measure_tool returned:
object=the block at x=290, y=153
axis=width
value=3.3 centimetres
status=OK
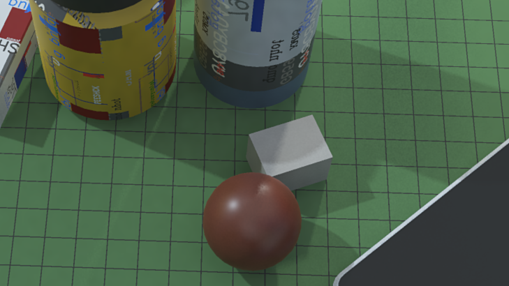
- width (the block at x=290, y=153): 3.3 centimetres
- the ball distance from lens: 38.5 centimetres
